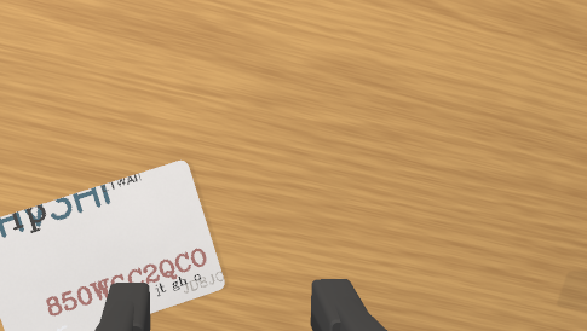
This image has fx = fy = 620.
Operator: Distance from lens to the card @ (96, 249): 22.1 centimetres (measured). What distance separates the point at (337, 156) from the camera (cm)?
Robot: about 24.1 centimetres
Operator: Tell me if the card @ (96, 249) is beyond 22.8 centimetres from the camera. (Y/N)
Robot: N
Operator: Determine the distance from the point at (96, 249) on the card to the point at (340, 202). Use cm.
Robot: about 9.4 centimetres
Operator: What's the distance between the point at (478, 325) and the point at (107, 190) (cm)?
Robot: about 15.6 centimetres
